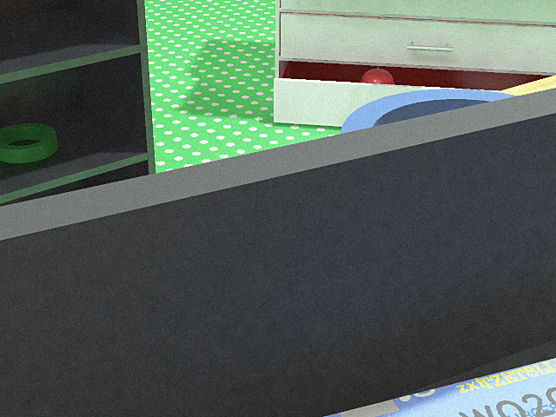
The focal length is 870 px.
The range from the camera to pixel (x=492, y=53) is 1990 millimetres.
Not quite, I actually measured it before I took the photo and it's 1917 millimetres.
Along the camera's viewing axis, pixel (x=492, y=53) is 1917 millimetres out.
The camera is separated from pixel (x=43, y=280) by 155 millimetres.
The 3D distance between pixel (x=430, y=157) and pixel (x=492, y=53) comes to 1816 millimetres.
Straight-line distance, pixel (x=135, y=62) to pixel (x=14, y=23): 221 millimetres.
